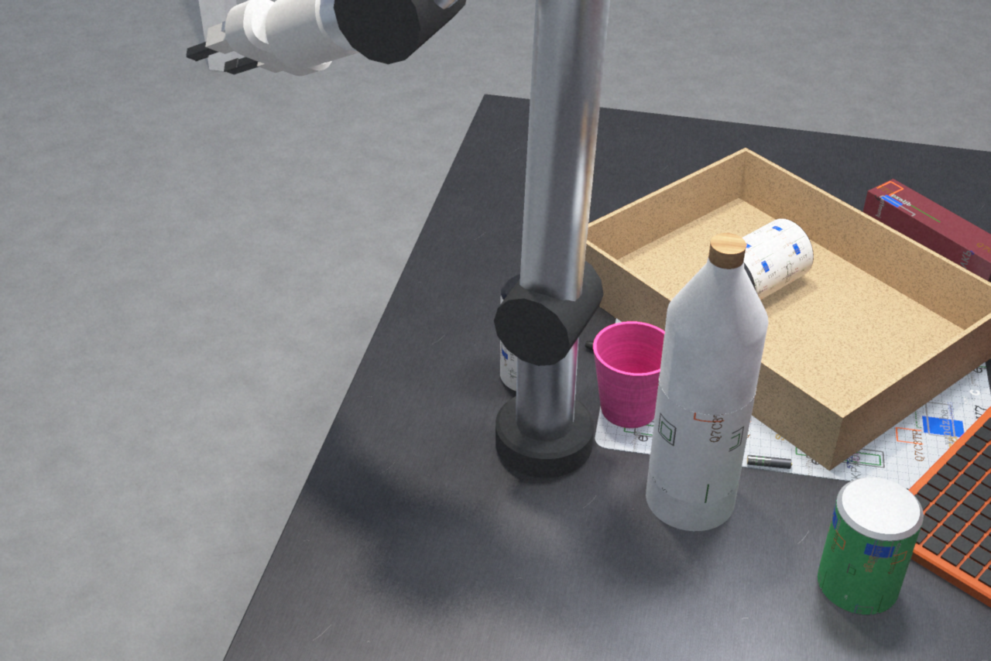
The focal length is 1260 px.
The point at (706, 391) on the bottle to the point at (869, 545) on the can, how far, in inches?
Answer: ~7.5 inches
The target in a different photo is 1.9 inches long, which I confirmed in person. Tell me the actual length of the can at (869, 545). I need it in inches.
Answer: 4.9 inches.
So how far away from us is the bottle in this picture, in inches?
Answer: I'd say 43.6 inches.
